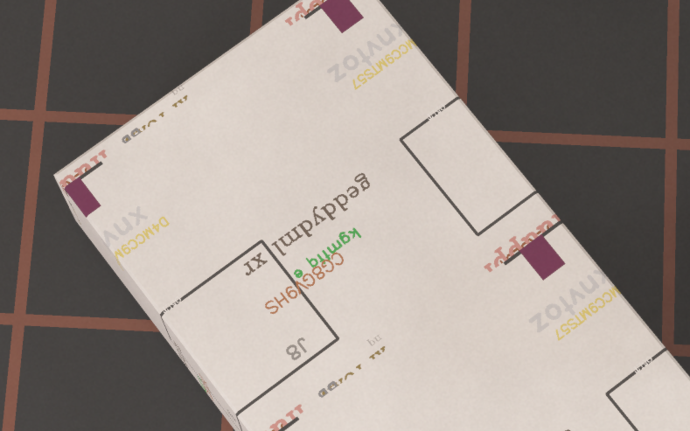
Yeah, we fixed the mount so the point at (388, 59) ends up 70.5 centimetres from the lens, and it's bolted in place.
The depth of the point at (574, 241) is 68.7 centimetres.
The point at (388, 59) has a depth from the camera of 70.5 centimetres.
